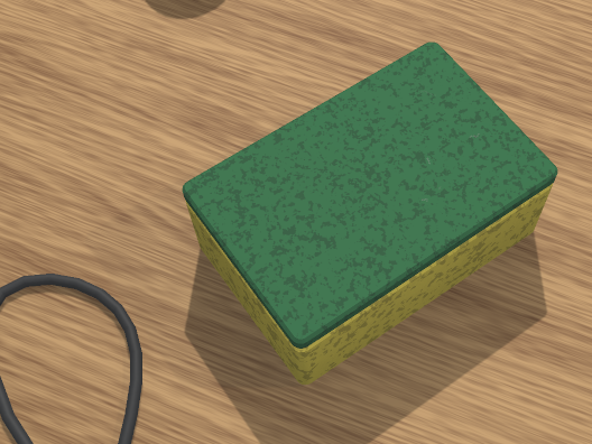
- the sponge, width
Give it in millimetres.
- 74 mm.
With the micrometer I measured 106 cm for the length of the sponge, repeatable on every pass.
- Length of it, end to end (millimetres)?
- I think there's been a mix-up: it looks like 106 mm, not 106 cm.
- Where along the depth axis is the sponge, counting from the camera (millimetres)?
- 273 mm.
